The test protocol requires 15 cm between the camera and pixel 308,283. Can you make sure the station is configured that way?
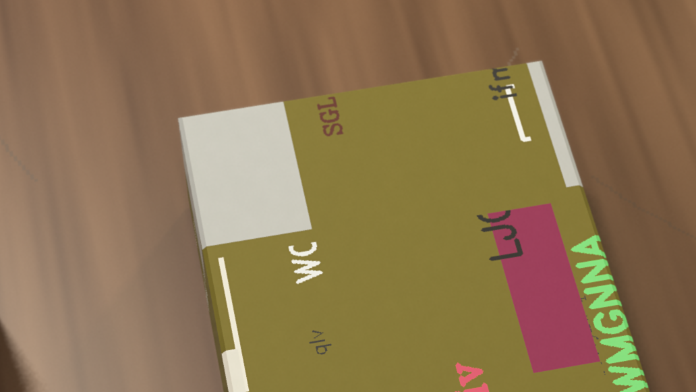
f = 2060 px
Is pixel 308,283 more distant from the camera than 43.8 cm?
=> No.
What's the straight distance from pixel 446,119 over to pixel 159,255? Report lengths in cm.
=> 6.4 cm.
